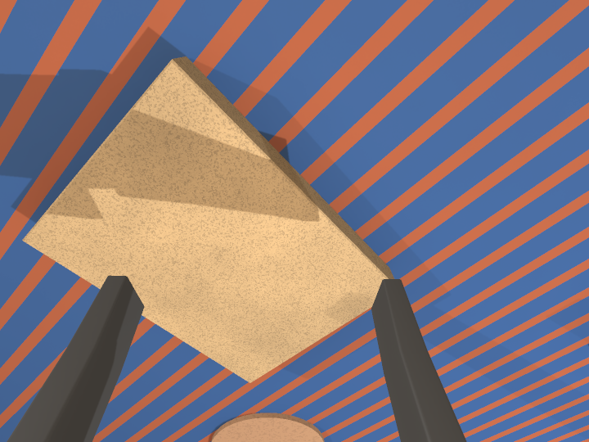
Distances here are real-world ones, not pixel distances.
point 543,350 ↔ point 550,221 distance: 116 millimeters
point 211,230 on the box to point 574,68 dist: 182 millimeters
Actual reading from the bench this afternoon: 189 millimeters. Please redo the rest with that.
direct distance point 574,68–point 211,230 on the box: 189 millimeters
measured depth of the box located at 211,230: 165 millimeters
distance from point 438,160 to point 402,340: 107 millimeters
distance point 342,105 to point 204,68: 67 millimeters
